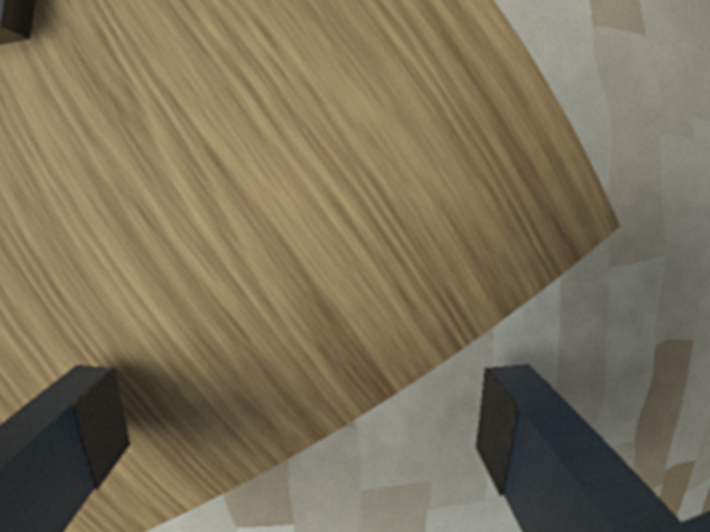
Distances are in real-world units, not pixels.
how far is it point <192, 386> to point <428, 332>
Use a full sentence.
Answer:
Measured point to point, point <192, 386> and point <428, 332> are 2.4 in apart.
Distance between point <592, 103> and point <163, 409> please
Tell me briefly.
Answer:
Straight-line distance, point <592, 103> to point <163, 409>: 5.5 in.
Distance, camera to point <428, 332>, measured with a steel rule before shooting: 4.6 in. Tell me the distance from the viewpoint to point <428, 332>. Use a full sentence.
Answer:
The depth of point <428, 332> is 4.6 in.
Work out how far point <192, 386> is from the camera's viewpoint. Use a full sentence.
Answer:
The depth of point <192, 386> is 4.5 in.
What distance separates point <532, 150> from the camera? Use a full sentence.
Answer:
Point <532, 150> sits 4.3 in from the camera.
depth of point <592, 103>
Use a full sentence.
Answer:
The distance between the lens and point <592, 103> is 4.3 in.
